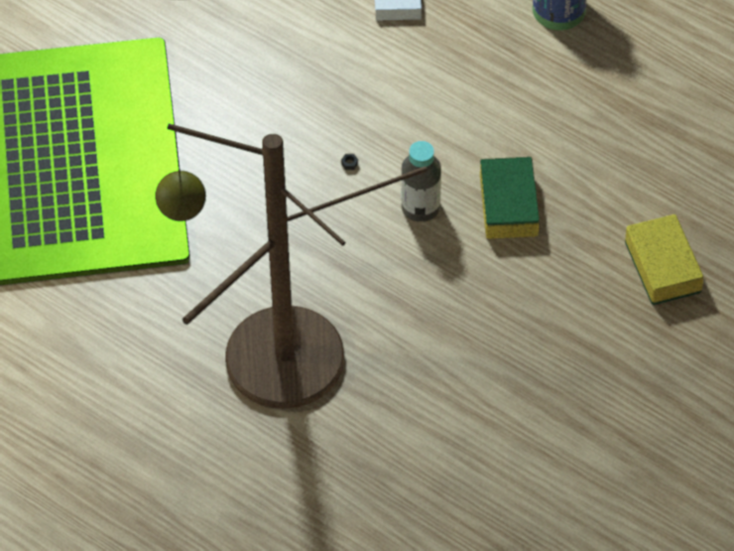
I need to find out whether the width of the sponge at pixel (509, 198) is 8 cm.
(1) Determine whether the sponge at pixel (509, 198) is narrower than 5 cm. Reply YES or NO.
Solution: NO
